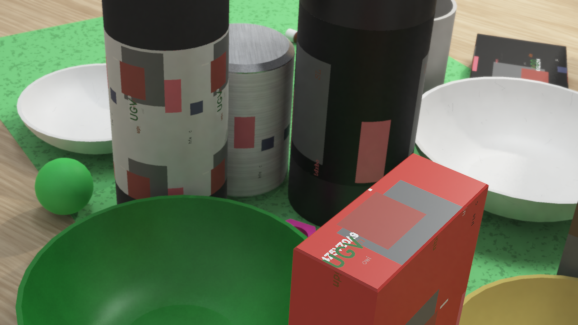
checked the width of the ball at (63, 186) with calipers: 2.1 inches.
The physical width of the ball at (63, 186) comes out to 2.1 inches.
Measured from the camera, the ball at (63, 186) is 31.3 inches away.
